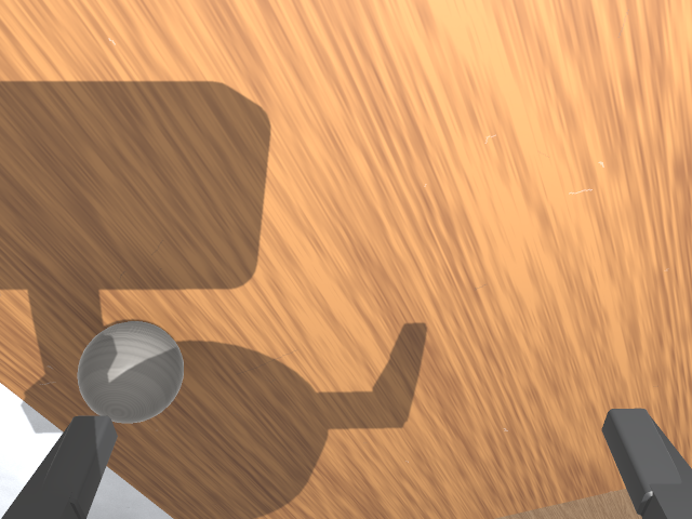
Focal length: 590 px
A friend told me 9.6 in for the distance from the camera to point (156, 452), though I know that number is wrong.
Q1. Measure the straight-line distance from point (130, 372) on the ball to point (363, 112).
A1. about 5.3 in

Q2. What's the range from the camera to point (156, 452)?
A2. about 12.9 in

